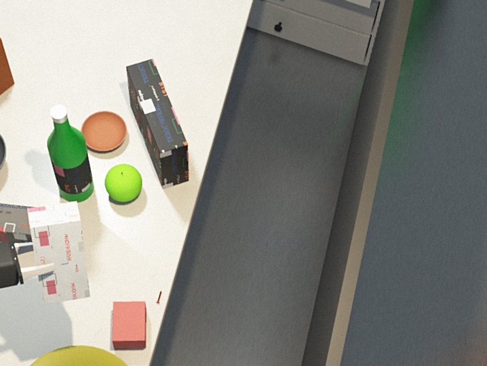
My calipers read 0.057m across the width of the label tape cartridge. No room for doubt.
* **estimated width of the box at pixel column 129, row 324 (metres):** 0.07
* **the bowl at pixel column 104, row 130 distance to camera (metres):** 2.21
